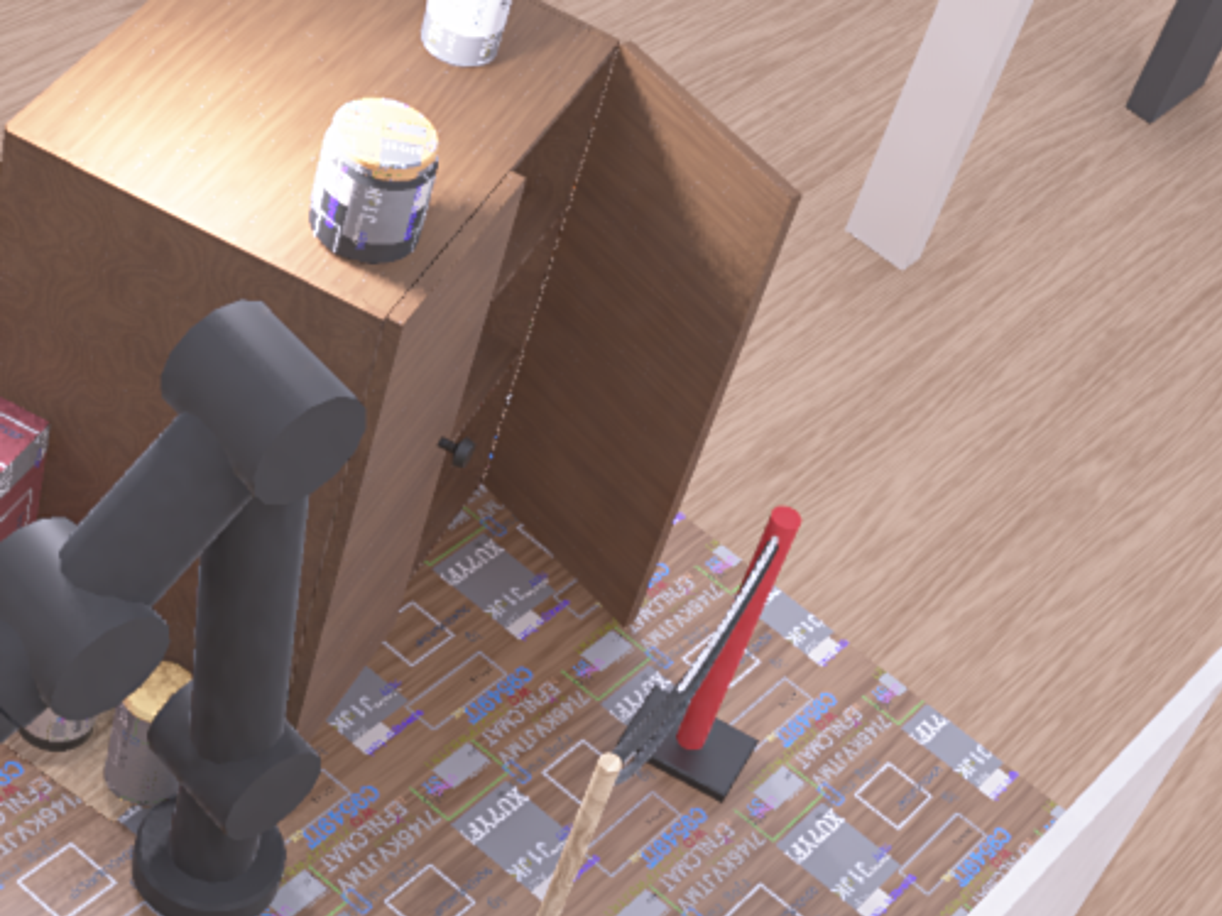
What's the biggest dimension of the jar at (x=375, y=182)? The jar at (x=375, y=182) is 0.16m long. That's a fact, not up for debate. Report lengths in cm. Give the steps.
Actual size = 16.0 cm, as given
Answer: 16.0 cm
